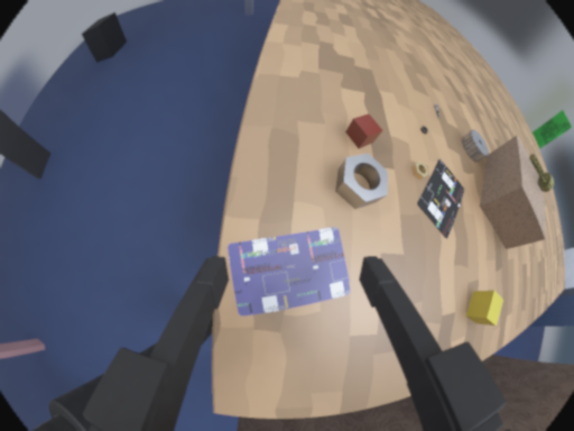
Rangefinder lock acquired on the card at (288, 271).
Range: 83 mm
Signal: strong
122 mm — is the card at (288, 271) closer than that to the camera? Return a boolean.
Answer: true
